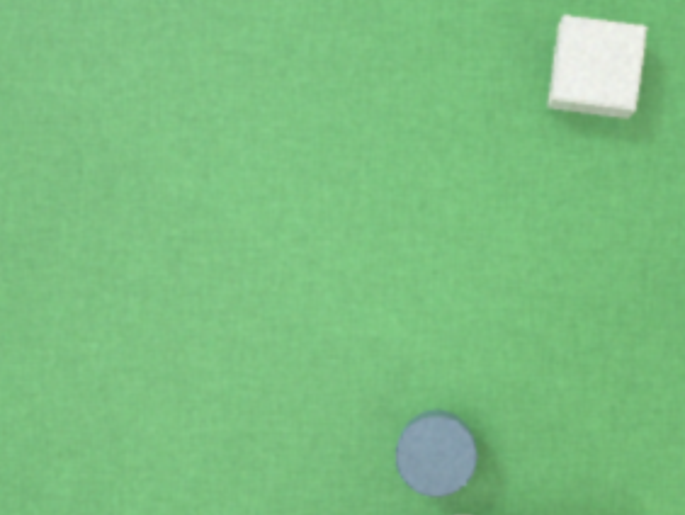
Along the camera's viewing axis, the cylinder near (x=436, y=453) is 14.7 inches out.
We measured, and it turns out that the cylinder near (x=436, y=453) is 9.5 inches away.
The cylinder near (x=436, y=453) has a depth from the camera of 9.5 inches.
